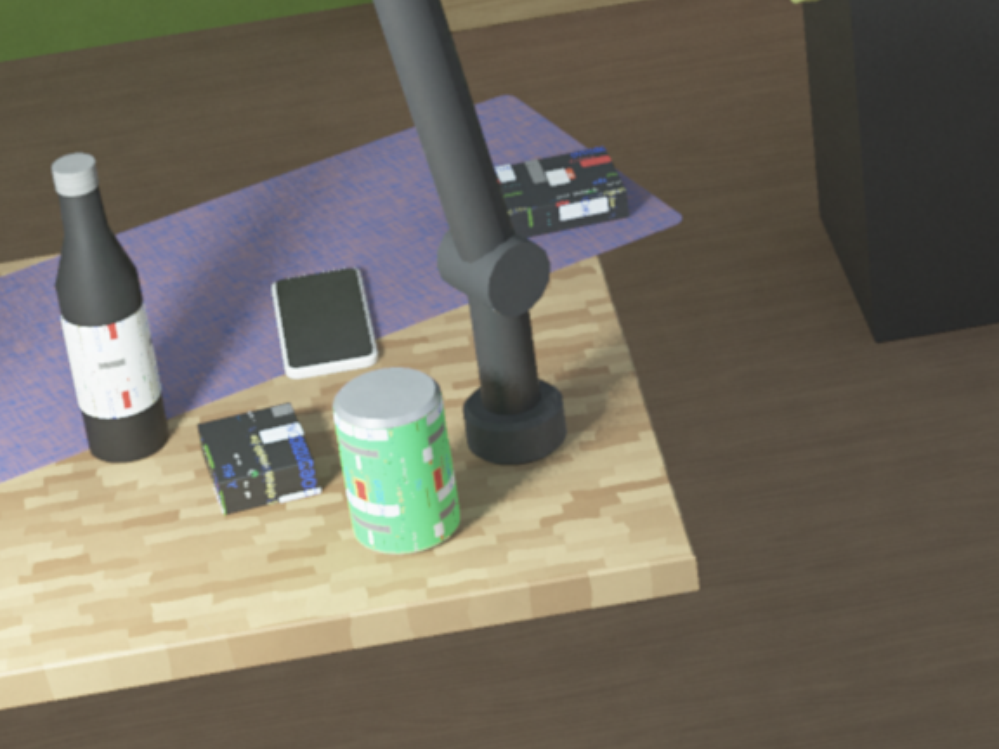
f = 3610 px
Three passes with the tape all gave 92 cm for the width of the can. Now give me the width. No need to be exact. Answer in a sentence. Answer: I think there's been a mix-up: it looks like 7 cm, not 92 cm.
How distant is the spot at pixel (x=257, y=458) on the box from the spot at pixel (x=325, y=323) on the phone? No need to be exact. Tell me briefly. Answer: Roughly 22 cm.
